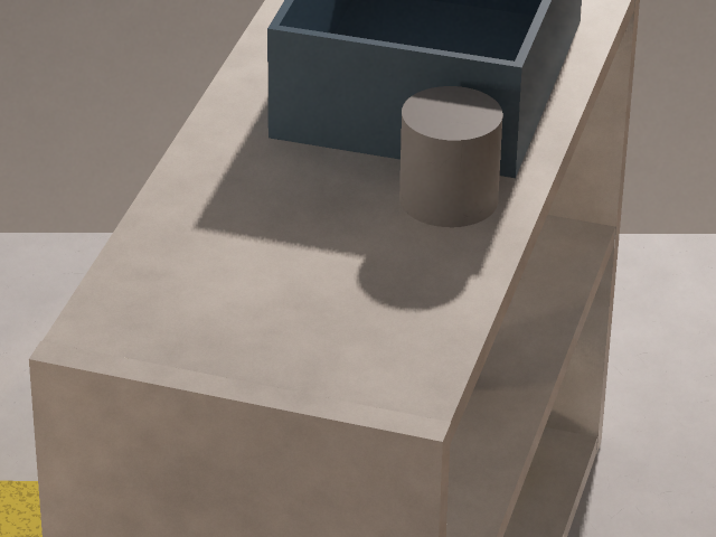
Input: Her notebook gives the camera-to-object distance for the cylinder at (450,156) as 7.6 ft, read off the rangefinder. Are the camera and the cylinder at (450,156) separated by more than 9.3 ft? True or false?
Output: false
